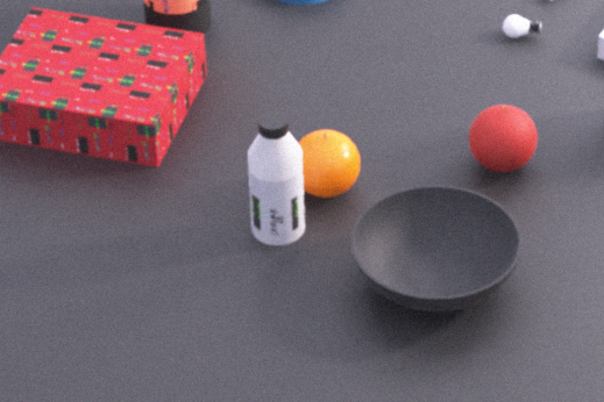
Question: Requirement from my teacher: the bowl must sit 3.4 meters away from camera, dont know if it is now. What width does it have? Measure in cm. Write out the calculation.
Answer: Distance from the camera ≈ 243.4 cm
Edge pixels: (352, 248), (520, 248)
Size in pixels = 520 - 352 = 168 px
Focal length ≈ 2440 px
True size = distance from the camera * size in pixels / focal length = 243.4 * 168 / 2440 = 16.8 cm
